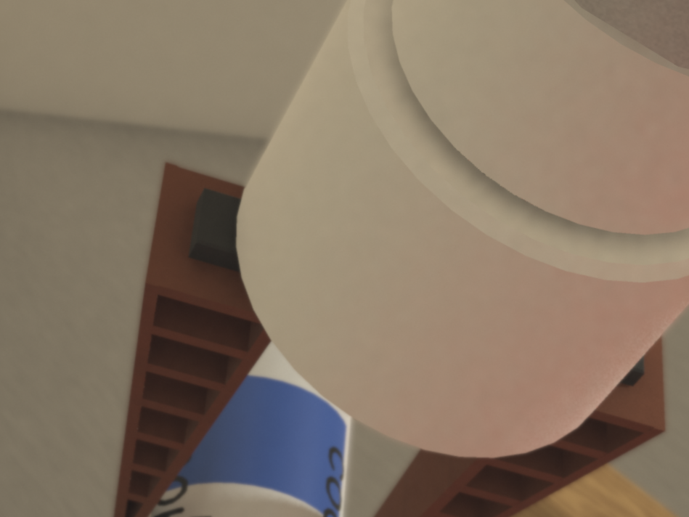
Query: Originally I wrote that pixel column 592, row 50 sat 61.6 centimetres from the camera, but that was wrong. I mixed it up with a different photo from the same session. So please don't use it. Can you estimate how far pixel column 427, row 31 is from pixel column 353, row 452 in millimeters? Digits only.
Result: 2513
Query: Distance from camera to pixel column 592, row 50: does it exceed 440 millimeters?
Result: nope
